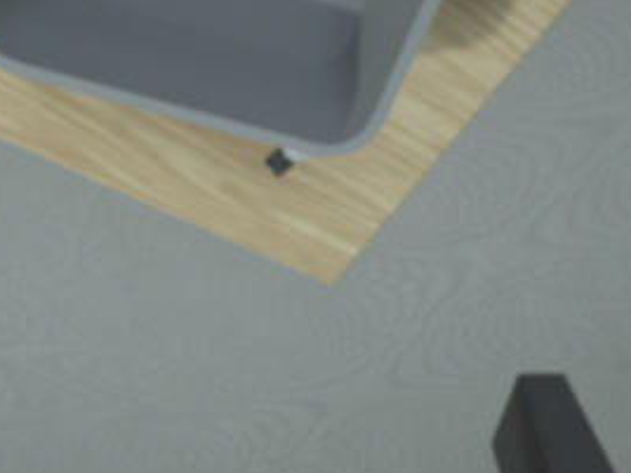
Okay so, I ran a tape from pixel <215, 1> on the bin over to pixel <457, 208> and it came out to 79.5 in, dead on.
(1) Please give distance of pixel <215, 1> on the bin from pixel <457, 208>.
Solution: 79.5 in
